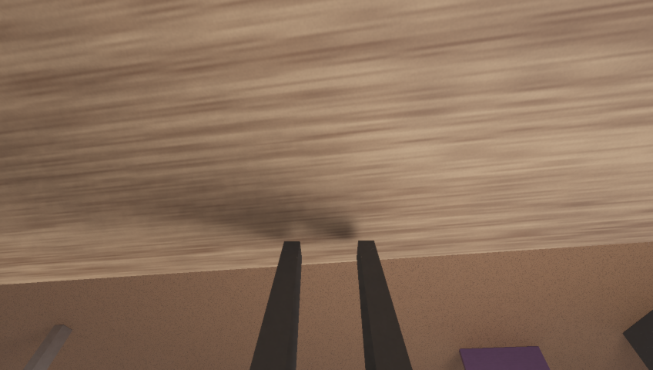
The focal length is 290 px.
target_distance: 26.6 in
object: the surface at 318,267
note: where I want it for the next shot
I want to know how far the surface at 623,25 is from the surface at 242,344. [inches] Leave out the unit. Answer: 98.5
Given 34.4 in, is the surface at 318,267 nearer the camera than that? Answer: no
